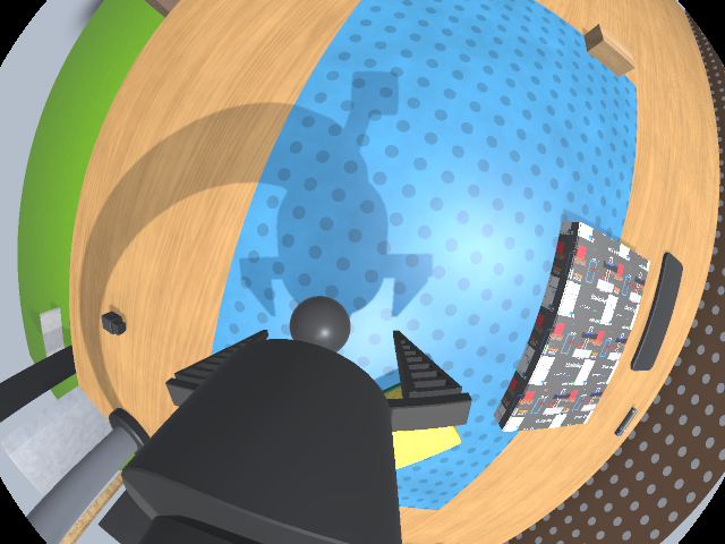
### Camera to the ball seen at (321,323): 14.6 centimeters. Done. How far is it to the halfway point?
7.3 centimeters

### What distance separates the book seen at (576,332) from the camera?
15.6 centimeters

